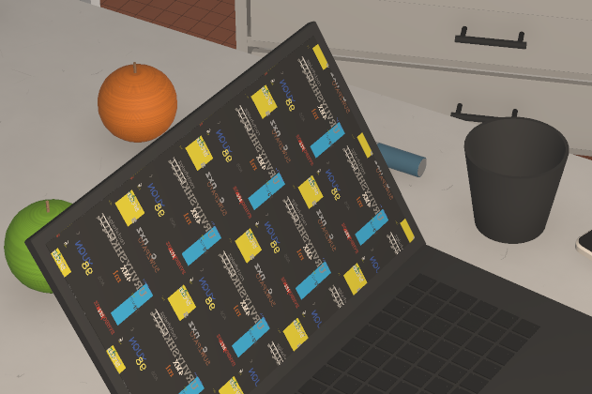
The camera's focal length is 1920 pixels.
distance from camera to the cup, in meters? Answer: 1.54 m
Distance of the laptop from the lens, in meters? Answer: 1.48 m
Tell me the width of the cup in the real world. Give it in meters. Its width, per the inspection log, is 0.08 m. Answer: 0.08 m
